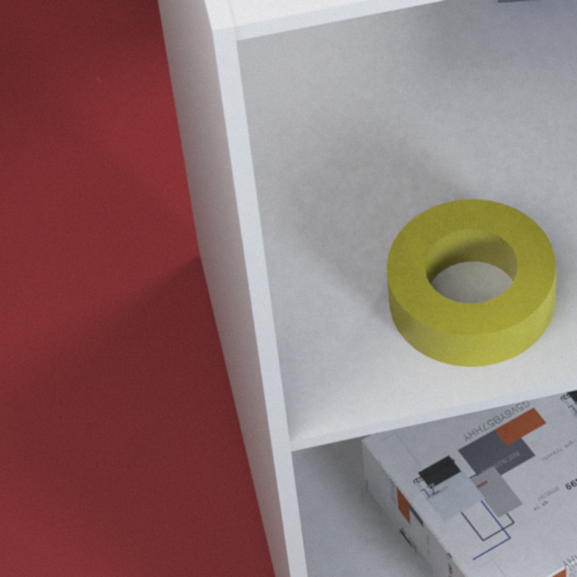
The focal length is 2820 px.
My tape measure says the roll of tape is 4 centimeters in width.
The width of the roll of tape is 4 centimeters.
